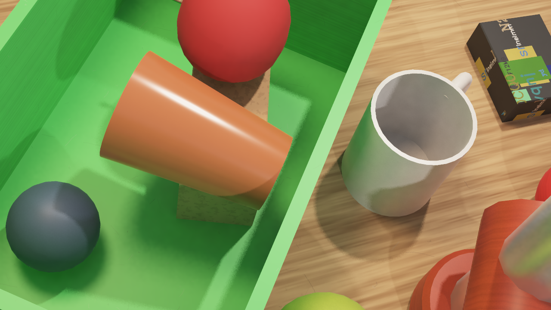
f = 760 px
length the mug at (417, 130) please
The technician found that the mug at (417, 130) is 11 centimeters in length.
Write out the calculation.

Actual size ≈ 11.0 cm (given)
No estimate is needed, so the answer is 11.0 cm.
